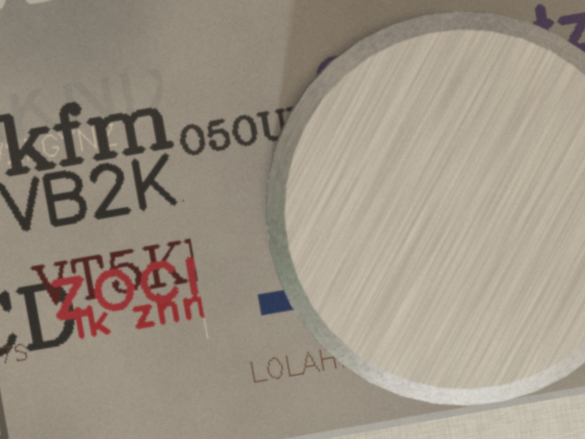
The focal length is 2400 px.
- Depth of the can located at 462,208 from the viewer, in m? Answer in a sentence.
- The range from the camera to the can located at 462,208 is 0.512 m.
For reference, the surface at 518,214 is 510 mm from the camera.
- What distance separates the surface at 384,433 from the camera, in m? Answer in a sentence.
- Along the camera's viewing axis, the surface at 384,433 is 1.275 m out.
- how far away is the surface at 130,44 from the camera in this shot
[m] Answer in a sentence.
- In camera coordinates, the surface at 130,44 has a depth of 0.542 m.
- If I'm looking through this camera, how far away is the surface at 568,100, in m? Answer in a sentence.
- The surface at 568,100 is at a depth of 0.509 m.
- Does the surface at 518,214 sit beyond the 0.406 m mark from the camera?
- yes
